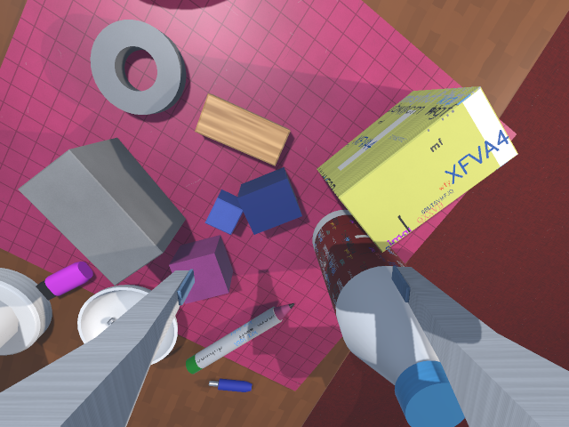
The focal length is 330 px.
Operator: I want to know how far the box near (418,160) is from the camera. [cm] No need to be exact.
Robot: 21
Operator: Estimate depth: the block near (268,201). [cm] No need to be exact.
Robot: 26
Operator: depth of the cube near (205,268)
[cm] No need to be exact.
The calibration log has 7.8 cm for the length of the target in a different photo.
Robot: 29
